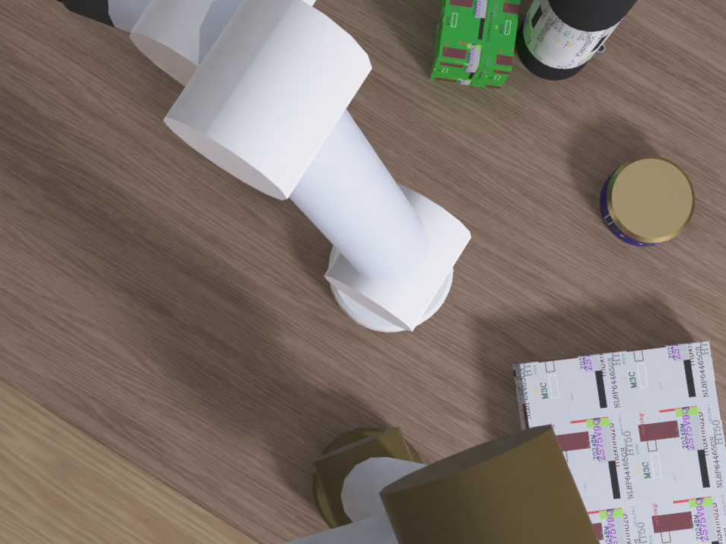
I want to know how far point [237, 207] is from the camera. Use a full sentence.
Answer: The camera sees point [237, 207] at a depth of 110.4 cm.
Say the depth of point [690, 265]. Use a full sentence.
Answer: Point [690, 265] sits 111.6 cm from the camera.
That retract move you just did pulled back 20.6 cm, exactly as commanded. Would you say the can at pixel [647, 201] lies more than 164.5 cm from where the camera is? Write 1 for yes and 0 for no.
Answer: 0
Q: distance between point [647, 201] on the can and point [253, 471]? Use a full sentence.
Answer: The vector from point [647, 201] on the can to point [253, 471] has a length of 45.4 cm.
